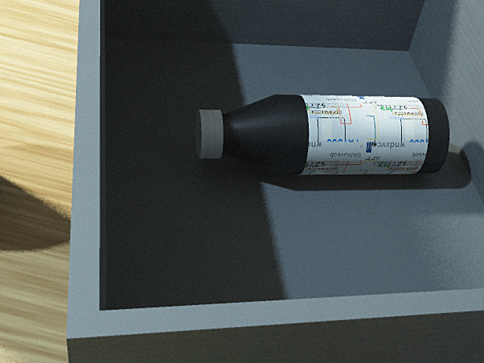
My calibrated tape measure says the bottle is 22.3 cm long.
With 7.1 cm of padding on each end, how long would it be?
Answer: 36.5 cm.
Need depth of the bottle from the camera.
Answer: 61.2 cm.
